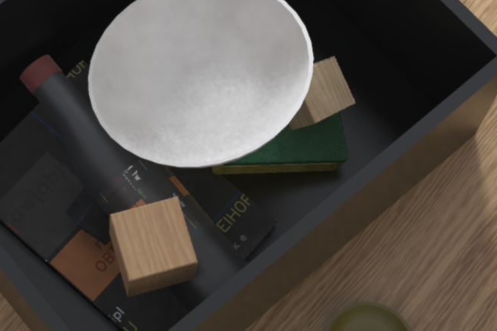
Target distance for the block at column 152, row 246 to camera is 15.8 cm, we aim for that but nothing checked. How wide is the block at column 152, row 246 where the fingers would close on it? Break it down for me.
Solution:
Depth ≈ 103.4 cm
Endpoints: (116, 256), (189, 236)
Size in the image = √((189 - 116)² + (256 - 236)²) = 76 px
Focal length ≈ 1430 px
True size = depth × size in the image / focal length = 103.4 × 76 / 1430 = 5.5 cm
